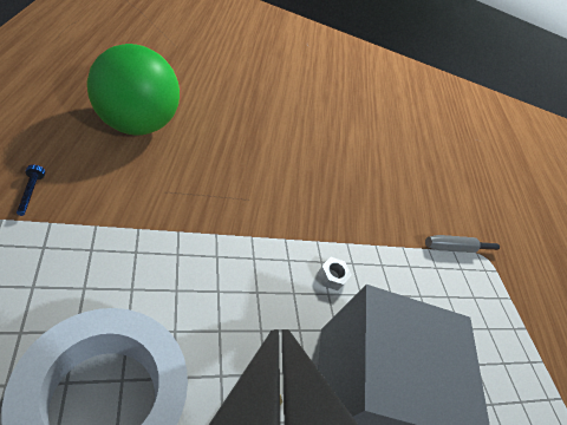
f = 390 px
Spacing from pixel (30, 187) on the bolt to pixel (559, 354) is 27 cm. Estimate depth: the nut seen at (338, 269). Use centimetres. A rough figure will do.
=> about 19 cm
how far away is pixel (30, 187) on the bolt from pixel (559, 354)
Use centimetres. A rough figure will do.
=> 27 cm
